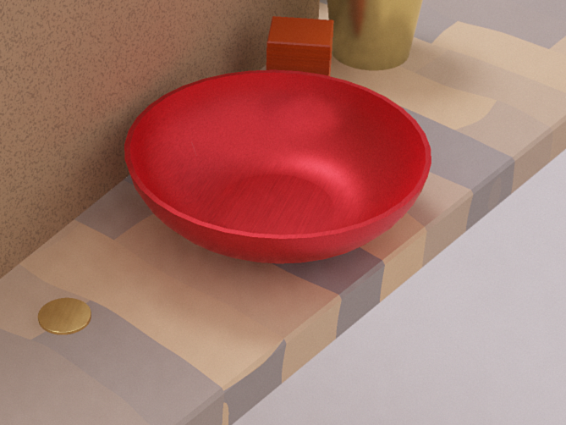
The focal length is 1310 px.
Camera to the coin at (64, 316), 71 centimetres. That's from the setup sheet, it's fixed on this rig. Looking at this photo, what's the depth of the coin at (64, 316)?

The depth is 71 centimetres.

